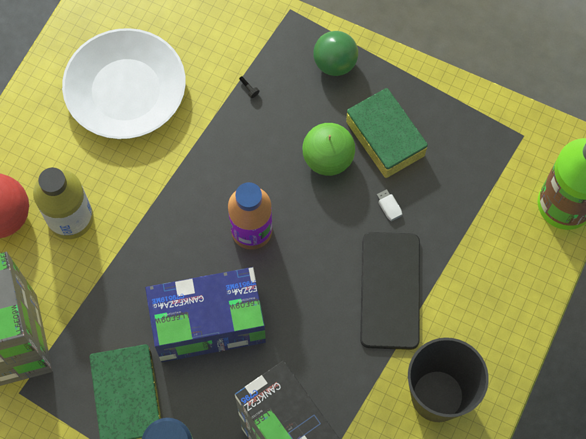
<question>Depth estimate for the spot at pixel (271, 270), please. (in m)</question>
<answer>Approximately 1.44 m.</answer>
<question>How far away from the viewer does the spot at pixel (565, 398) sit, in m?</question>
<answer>Approximately 2.19 m.</answer>
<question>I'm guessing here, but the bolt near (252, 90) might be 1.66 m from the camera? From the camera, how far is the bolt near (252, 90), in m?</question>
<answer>Approximately 1.51 m.</answer>
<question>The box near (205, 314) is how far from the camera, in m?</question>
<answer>Approximately 1.35 m.</answer>
